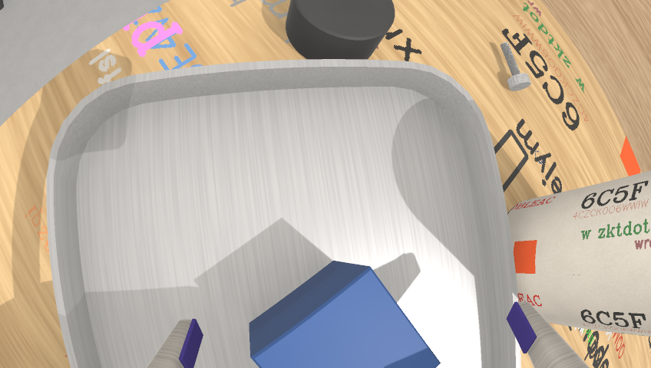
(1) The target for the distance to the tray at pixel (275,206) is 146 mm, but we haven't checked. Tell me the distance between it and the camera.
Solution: around 123 mm
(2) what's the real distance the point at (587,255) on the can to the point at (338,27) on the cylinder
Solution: around 130 mm
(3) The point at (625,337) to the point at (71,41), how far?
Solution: around 1623 mm
